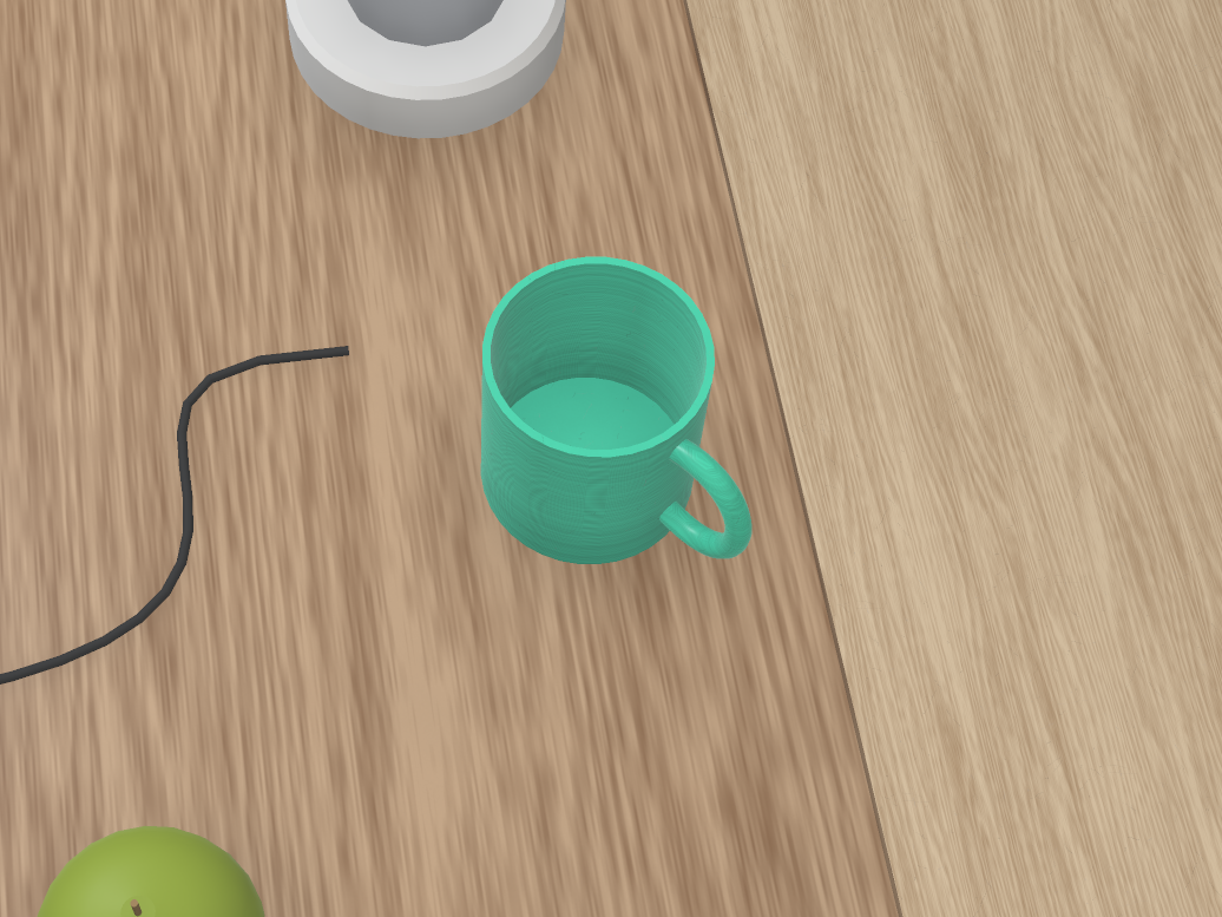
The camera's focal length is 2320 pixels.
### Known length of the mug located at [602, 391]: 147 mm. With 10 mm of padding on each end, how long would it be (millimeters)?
167 mm

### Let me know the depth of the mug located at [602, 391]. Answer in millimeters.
1164 mm

